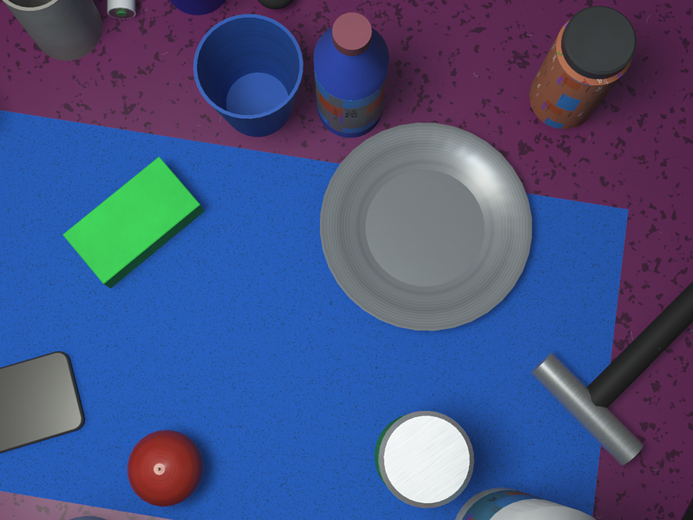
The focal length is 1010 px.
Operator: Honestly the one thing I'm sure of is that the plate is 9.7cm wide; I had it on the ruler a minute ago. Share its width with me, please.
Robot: 9.7cm
